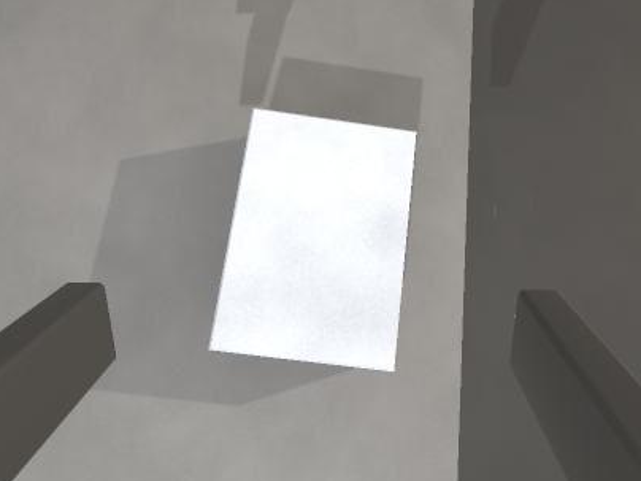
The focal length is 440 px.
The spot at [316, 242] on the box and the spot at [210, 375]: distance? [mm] About 66mm apart.
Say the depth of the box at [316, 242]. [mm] Depth: 151mm.
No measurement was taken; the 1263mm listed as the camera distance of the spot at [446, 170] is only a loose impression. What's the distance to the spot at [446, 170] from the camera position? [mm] Depth: 184mm.
